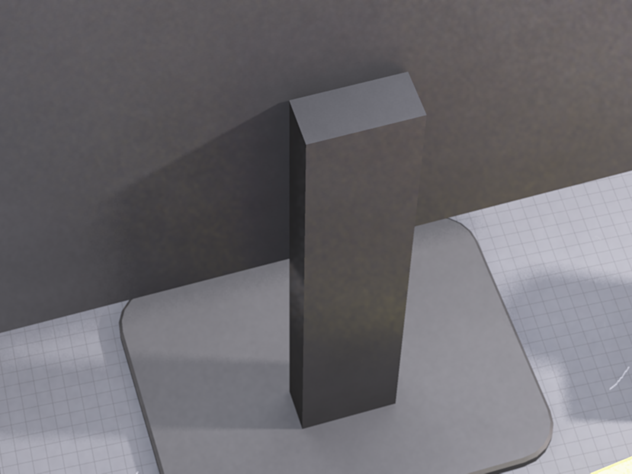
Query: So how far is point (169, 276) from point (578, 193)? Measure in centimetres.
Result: Estimated: 32.7 cm.
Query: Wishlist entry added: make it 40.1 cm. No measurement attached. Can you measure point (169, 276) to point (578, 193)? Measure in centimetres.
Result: That's roughly 32.7 cm.
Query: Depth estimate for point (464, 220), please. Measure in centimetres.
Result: Point (464, 220) sits about 108.1 cm away.
